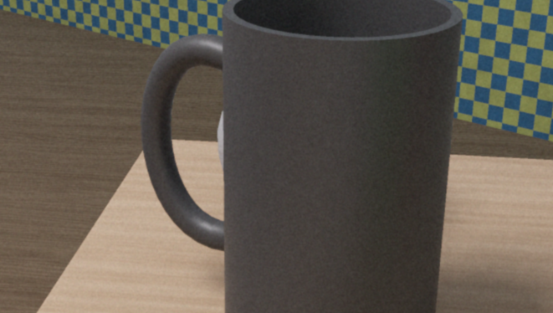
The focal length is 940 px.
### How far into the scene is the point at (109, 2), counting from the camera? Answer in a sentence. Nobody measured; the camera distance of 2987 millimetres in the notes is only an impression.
The camera is separated from the point at (109, 2) by 3961 millimetres.

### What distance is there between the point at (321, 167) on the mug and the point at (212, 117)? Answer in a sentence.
The vector from the point at (321, 167) on the mug to the point at (212, 117) has a length of 2845 millimetres.

